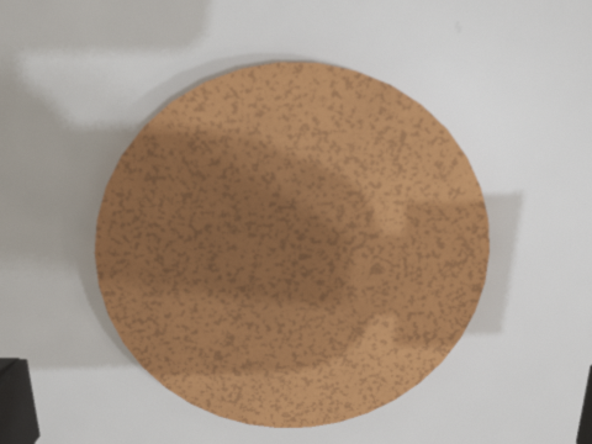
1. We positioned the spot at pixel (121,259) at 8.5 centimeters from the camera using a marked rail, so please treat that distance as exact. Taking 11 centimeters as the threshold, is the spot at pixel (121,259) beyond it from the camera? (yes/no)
no
